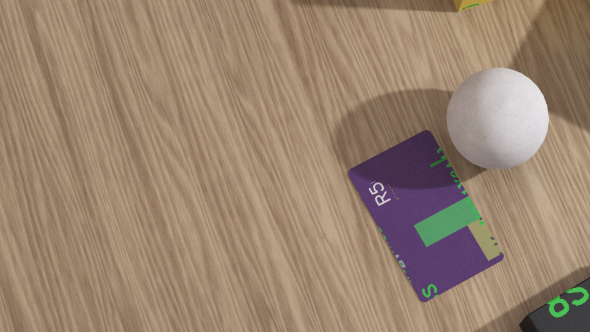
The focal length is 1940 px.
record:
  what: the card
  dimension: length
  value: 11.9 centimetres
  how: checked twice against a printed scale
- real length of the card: 11.9 centimetres
